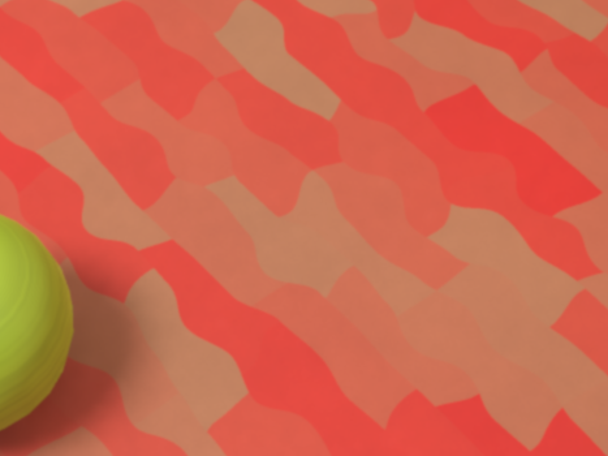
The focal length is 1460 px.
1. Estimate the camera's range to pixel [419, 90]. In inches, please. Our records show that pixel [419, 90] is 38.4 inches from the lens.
Using the given value, 38.4 inches.
